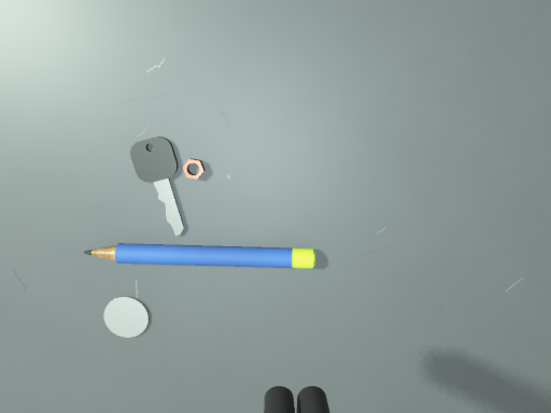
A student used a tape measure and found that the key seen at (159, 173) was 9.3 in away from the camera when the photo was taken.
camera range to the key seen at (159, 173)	9.3 in.
